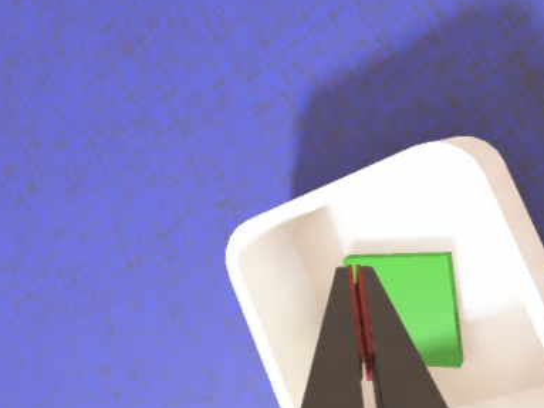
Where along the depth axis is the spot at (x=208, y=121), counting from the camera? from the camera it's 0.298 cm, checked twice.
About 0.298m, going by the photo. Is 0.298 cm a typo?
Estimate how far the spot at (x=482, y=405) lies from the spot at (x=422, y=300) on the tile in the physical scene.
0.047m.
